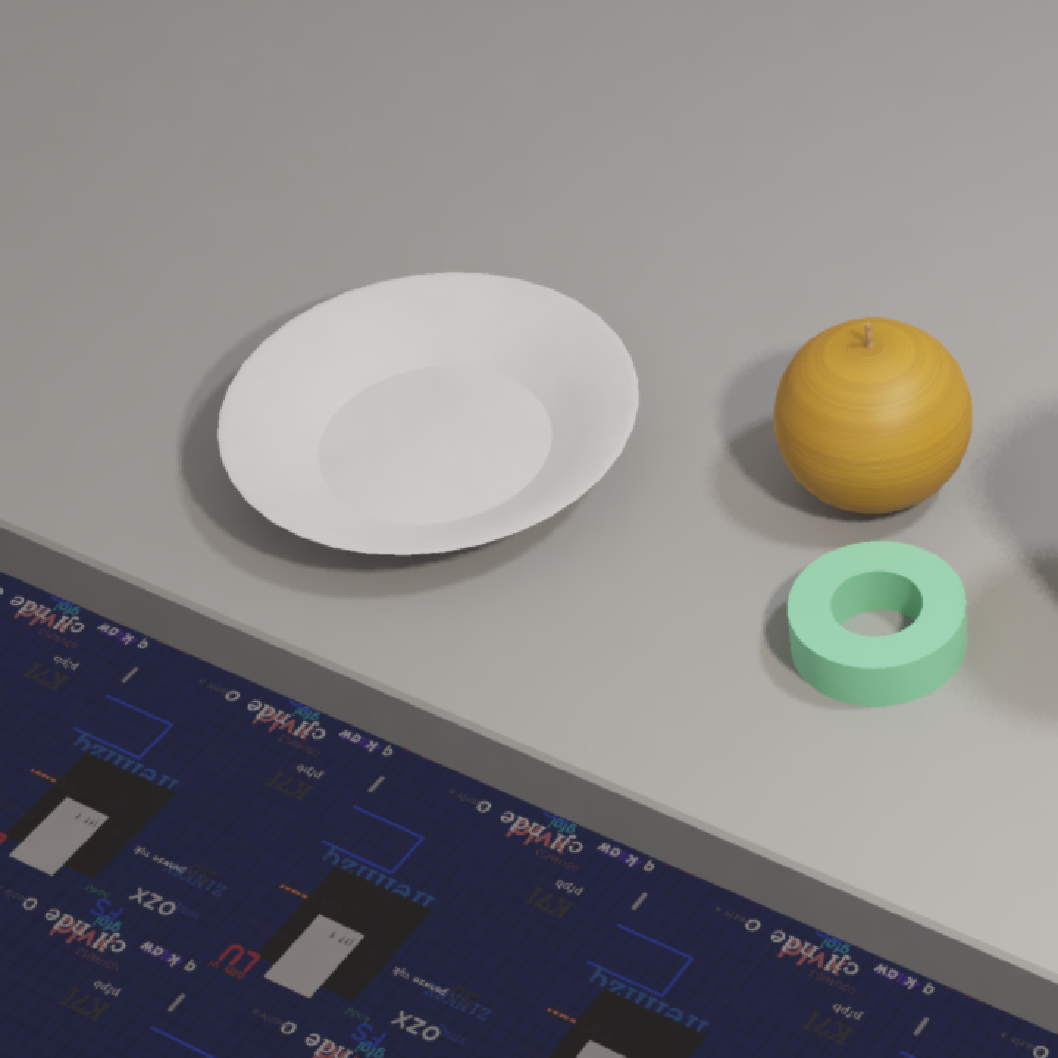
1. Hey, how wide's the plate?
0.15 m
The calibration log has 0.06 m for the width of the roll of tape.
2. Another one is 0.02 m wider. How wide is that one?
0.08 m
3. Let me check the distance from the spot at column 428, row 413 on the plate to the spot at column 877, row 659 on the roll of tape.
0.22 m
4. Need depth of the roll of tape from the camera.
1.23 m
